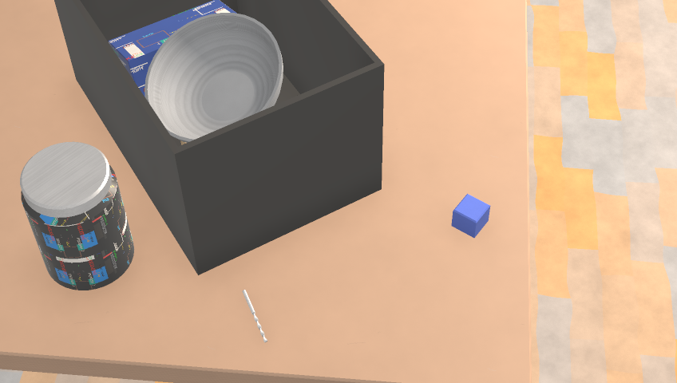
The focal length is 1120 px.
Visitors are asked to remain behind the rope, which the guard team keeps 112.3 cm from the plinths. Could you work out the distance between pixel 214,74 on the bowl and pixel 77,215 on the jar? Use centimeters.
22.5 cm

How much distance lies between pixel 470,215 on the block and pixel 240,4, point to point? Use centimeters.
37.6 cm

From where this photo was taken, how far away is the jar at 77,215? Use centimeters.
94.6 cm

